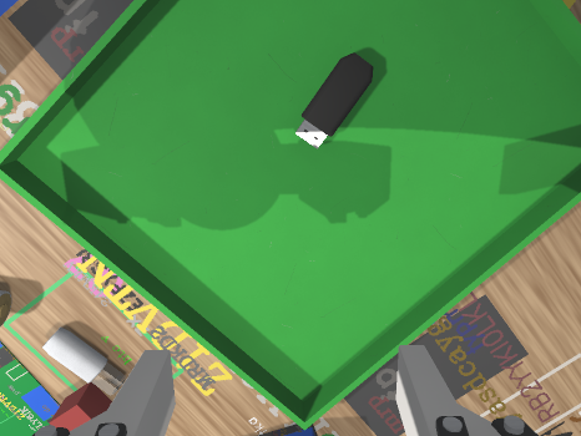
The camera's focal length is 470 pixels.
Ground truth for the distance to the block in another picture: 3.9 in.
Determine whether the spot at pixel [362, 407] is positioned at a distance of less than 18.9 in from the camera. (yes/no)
Yes

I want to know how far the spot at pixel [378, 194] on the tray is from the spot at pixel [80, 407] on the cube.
8.1 in

